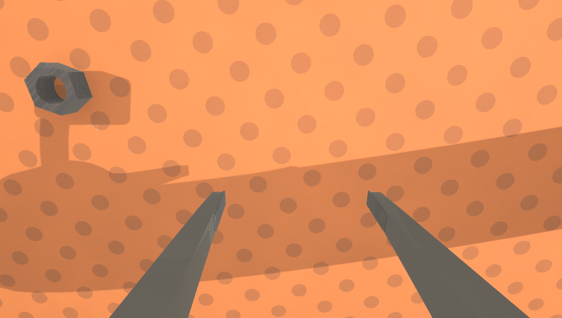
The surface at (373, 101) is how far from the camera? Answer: Around 0.174 m.
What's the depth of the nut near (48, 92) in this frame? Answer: Around 0.167 m.
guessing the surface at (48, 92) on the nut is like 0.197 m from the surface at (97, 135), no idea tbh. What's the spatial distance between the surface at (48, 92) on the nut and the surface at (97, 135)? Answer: Around 0.034 m.
